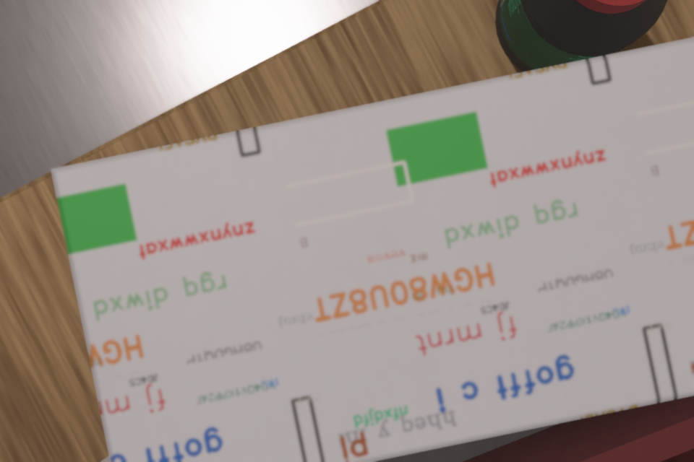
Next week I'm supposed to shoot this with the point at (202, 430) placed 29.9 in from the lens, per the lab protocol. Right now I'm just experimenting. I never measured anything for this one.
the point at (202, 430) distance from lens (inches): 8.6
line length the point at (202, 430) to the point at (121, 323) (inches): 0.9
